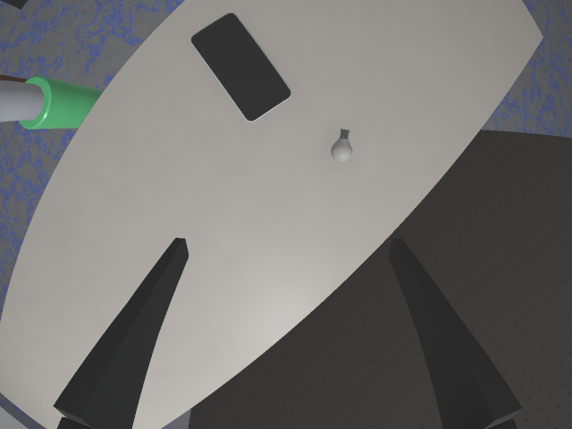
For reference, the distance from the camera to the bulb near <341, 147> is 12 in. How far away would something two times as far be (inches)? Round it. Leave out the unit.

24

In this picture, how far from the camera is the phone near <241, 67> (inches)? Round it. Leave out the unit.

11

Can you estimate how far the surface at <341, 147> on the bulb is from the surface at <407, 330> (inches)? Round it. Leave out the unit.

17

